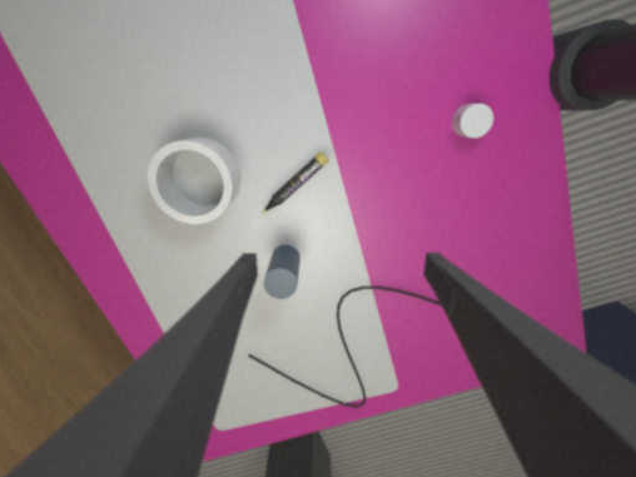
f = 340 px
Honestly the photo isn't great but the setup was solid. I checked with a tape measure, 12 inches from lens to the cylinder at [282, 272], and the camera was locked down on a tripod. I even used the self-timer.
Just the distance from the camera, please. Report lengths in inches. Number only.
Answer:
12
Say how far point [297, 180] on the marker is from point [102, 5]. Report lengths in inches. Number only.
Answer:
8.4
